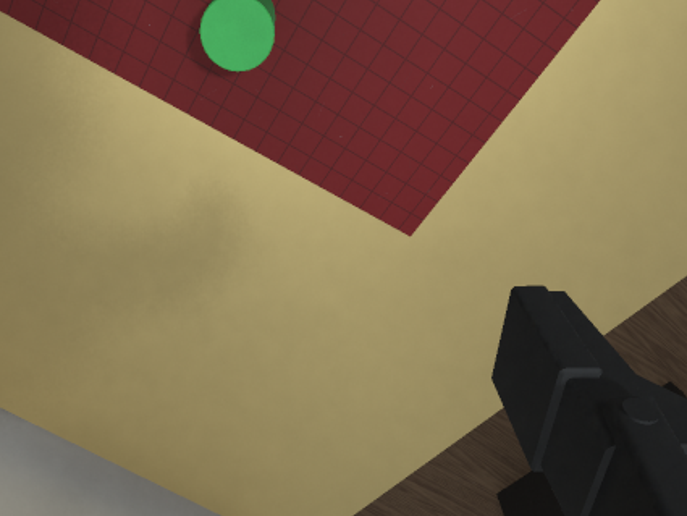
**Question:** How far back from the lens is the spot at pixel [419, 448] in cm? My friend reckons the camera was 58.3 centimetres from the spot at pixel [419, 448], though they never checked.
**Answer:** 66.2 centimetres.

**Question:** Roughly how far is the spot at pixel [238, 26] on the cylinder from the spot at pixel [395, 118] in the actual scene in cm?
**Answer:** 14.7 centimetres.

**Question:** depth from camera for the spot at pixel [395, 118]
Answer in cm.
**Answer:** 46.5 centimetres.

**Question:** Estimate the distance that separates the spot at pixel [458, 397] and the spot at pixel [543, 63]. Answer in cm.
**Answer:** 32.9 centimetres.

